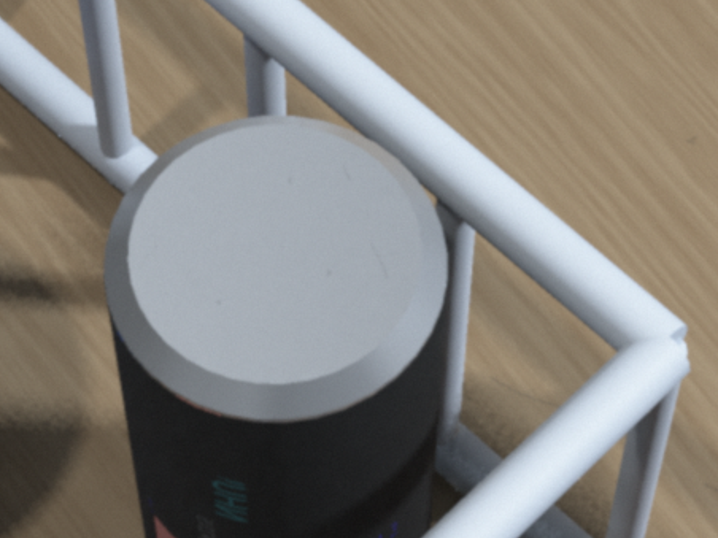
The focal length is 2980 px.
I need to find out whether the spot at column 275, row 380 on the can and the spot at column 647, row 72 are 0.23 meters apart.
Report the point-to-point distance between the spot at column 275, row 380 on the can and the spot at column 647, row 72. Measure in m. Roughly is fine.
0.21 meters
